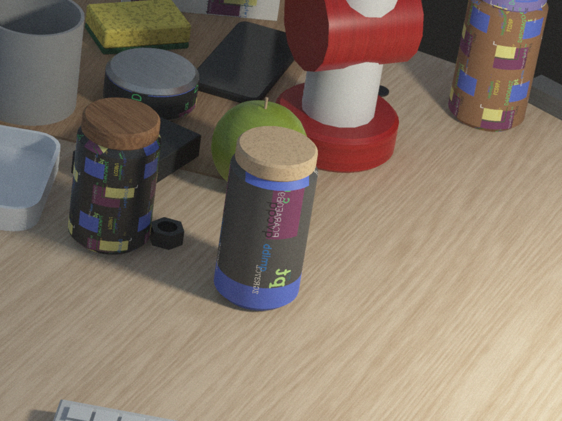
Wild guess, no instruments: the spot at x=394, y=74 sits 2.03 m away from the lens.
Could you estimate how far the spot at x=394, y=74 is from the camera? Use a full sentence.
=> The scene depth at the spot at x=394, y=74 is 2.13 m.
